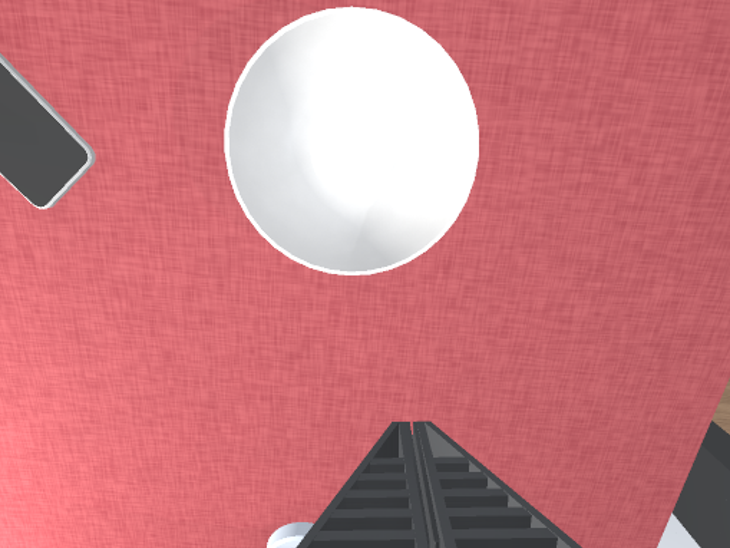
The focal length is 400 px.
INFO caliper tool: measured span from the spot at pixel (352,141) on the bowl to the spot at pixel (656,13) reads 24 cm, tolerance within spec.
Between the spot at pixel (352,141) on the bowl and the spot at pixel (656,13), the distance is 24 cm.
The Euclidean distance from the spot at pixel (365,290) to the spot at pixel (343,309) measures 3 cm.
